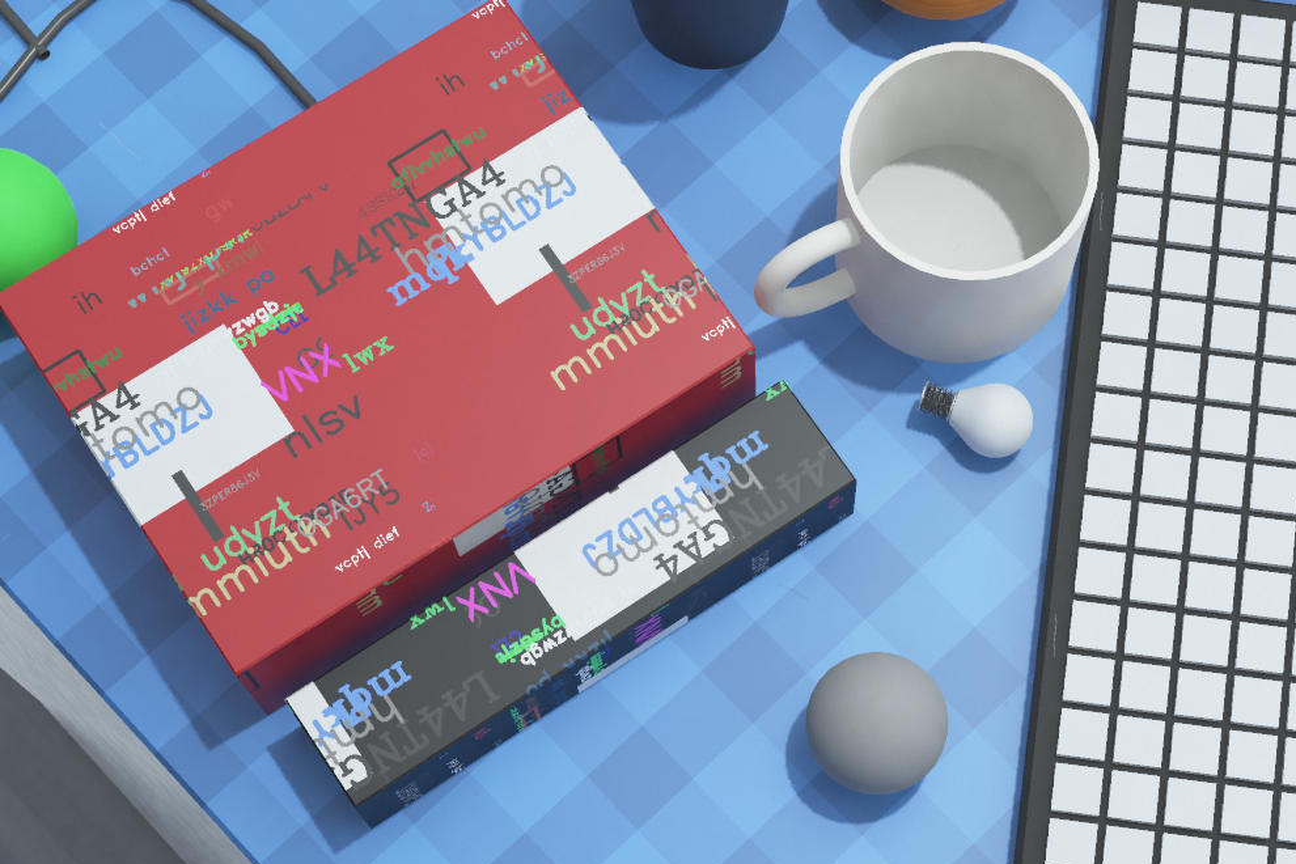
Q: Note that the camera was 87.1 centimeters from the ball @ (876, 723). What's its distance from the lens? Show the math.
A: Depth = 87.1 cm, as given
There's nothing to calculate: the depth is 87.1 cm.
